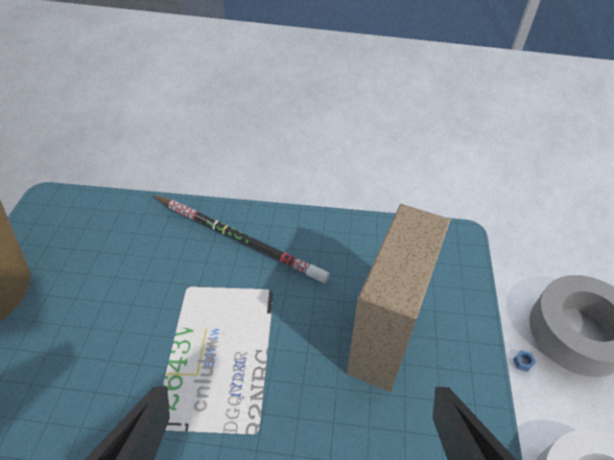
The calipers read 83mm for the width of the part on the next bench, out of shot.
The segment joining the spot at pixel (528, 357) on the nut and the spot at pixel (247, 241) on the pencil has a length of 181mm.
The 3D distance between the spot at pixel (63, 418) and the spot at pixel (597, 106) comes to 468mm.
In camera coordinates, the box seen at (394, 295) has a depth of 200mm.
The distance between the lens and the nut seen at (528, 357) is 266mm.
